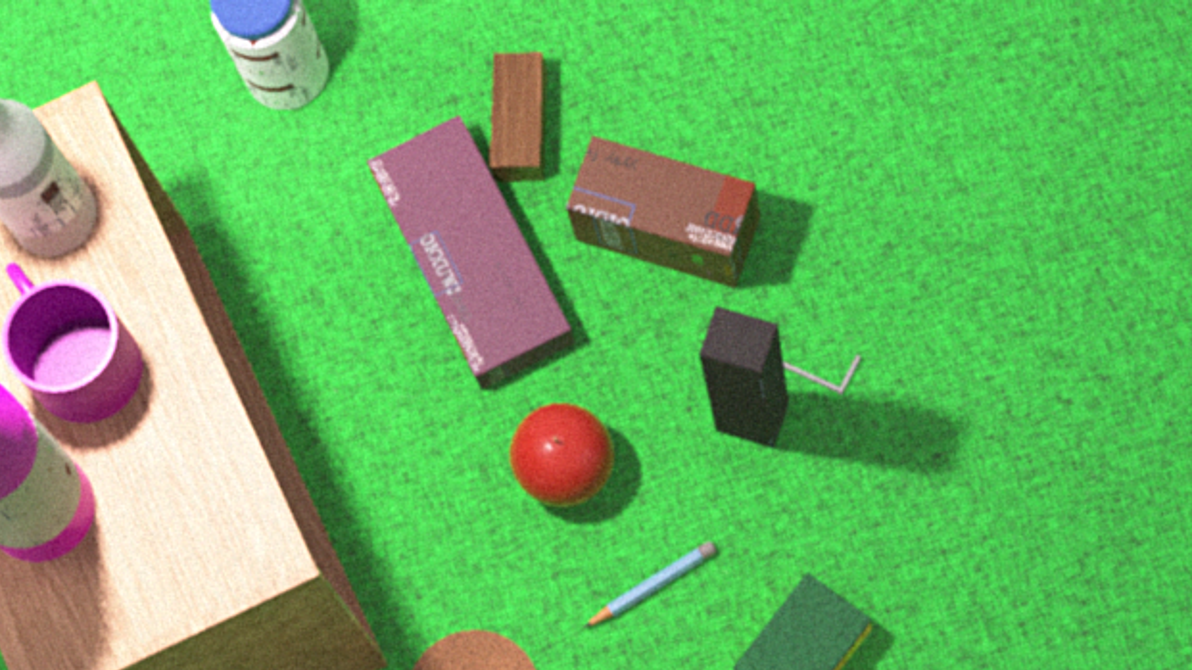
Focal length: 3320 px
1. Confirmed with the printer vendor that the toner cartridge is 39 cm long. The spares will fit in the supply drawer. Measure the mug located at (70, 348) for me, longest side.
About 11 cm.
